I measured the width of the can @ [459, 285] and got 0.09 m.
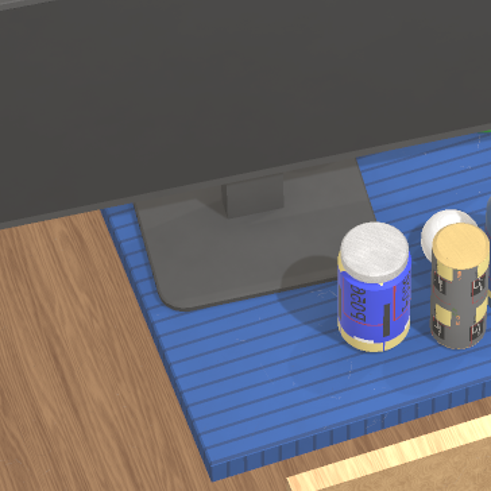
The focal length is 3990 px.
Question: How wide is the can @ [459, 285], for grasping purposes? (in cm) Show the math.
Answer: Real size = 9.0 cm, as given
Answer: 9.0 cm
